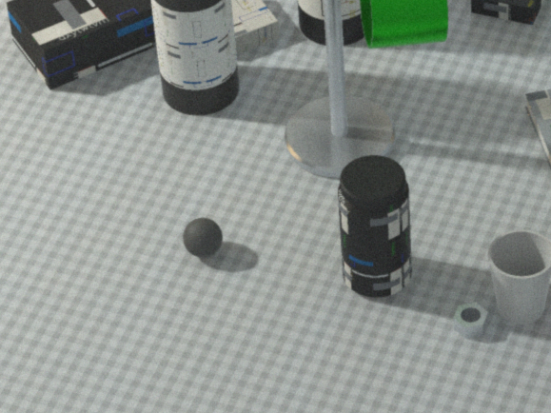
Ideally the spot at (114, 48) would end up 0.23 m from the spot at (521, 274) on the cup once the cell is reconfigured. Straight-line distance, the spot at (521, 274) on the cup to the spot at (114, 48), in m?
0.58
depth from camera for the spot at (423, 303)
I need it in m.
2.86
